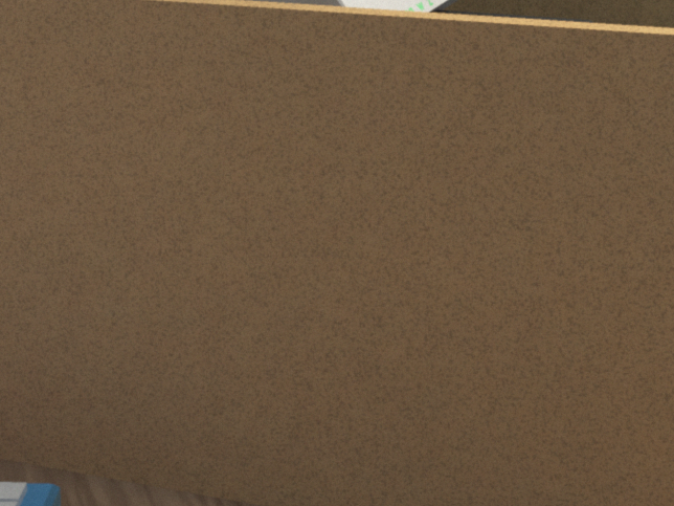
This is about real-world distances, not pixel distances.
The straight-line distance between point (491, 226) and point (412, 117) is 4.2 centimeters.
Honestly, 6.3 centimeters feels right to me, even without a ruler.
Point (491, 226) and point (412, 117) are 4.2 centimeters apart.
